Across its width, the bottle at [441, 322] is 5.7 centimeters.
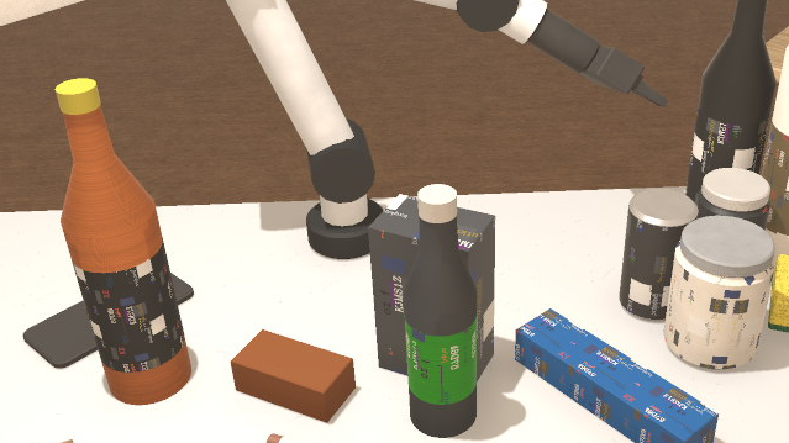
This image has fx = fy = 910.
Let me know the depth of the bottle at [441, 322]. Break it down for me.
Real size = 5.7 cm (from the question)
Endpoints: (405, 310), (475, 310)
Size in pixels = 475 - 405 = 70 px
Distance from the camera = focal length * real size / size in pixels = 910 * 5.7 / 70 = 74.1 cm
